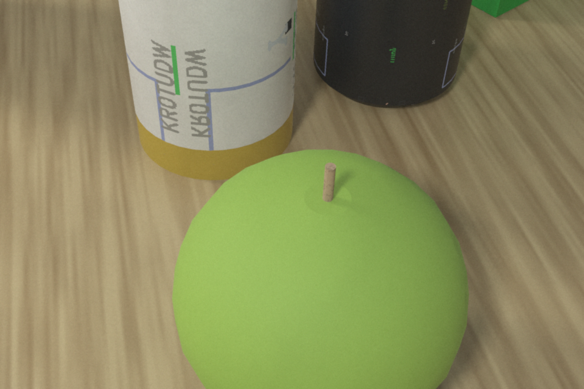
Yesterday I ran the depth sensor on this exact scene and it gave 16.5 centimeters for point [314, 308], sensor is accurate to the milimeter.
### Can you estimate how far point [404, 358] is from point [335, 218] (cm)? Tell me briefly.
The segment joining point [335, 218] and point [404, 358] has a length of 3.5 centimeters.

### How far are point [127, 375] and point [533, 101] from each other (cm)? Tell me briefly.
Taking depth into account, point [127, 375] and point [533, 101] are 20.5 centimeters apart.

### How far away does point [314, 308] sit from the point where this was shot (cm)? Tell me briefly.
The camera sees point [314, 308] at a depth of 16.5 centimeters.

